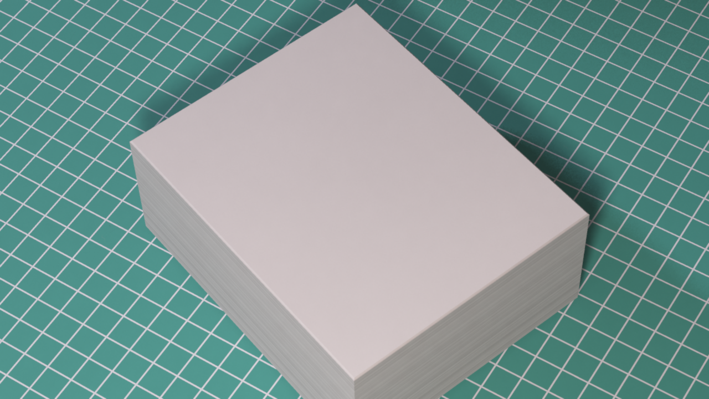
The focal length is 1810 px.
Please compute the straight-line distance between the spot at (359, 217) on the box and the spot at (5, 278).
roughly 18.3 cm
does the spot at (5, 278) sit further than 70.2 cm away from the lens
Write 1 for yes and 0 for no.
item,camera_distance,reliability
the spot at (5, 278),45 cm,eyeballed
1
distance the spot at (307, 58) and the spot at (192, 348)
roughly 14.5 cm
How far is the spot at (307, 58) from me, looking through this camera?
roughly 84.6 cm
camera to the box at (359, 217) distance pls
roughly 79.1 cm
